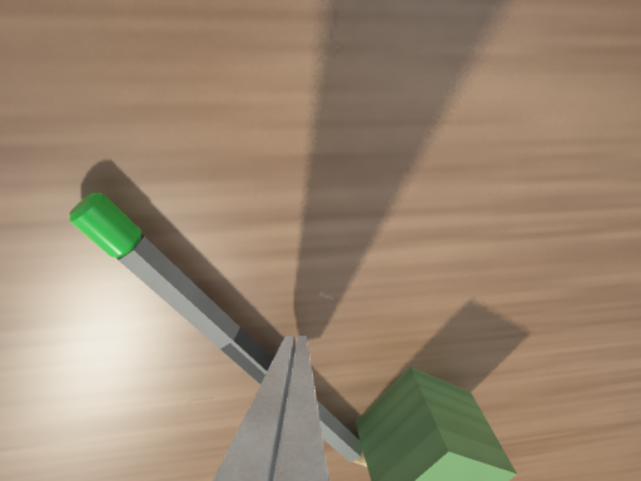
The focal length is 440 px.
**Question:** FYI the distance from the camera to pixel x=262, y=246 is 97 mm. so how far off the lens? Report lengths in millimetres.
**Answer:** 97 mm.

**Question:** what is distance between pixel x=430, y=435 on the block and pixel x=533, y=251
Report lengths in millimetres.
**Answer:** 53 mm.

